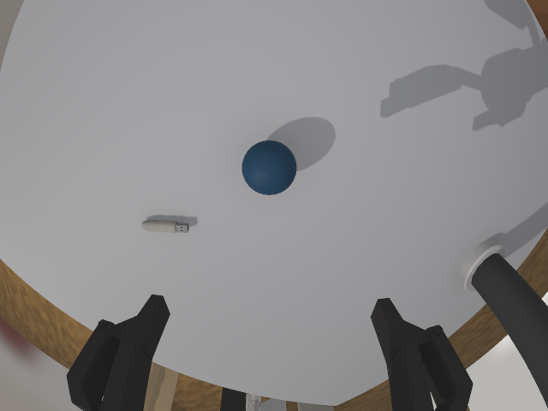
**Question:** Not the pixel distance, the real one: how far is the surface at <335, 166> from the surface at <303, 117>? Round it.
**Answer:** 5 cm

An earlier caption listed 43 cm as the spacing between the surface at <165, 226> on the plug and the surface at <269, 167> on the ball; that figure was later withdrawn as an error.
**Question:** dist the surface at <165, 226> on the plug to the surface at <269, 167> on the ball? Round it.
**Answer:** 13 cm

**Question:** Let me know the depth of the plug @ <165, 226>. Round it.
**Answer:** 22 cm

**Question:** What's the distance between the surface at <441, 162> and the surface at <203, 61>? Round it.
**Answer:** 25 cm

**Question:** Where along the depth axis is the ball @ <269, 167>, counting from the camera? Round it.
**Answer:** 17 cm

